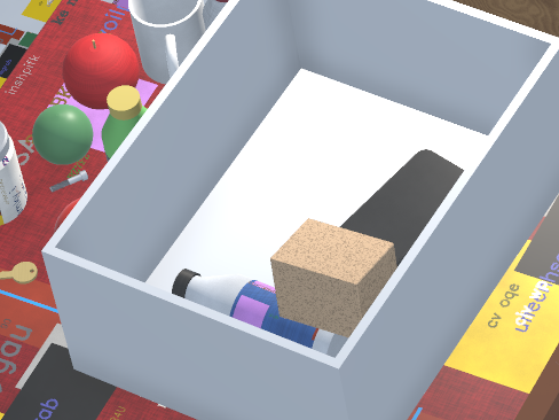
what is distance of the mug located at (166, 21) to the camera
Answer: 401 cm
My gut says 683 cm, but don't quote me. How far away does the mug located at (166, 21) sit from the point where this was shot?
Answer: 401 cm
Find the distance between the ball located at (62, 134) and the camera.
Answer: 390 cm
